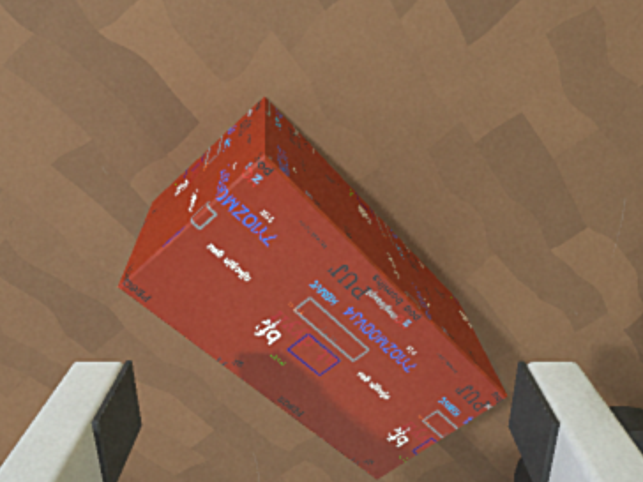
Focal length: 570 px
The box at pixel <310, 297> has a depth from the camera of 17.3 cm.
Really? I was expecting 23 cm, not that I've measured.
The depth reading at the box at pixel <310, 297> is 17.3 cm.
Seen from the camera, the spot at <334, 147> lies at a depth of 21.6 cm.
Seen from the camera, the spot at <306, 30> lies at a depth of 19.5 cm.
